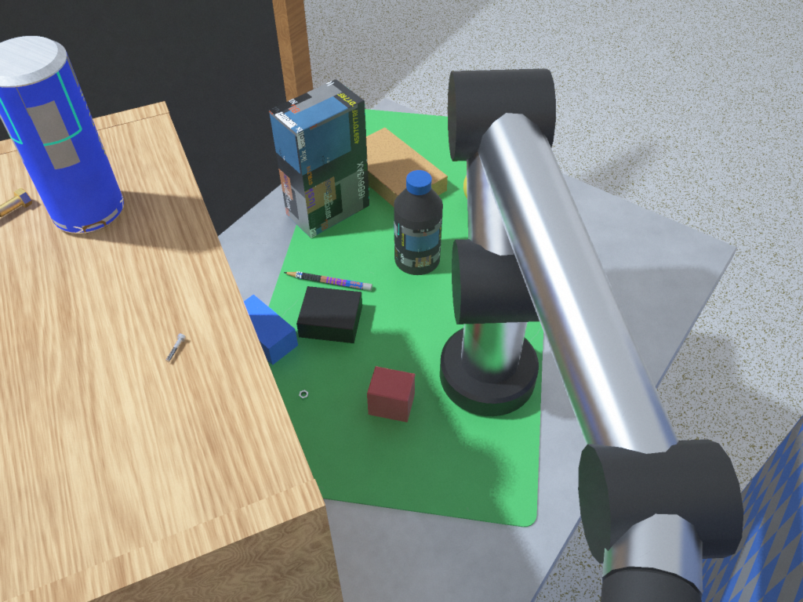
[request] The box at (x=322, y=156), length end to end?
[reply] About 0.186 m.
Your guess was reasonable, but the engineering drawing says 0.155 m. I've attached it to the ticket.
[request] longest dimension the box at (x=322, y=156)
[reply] 0.155 m.
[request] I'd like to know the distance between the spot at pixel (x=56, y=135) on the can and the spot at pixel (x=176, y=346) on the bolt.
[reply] About 0.132 m.
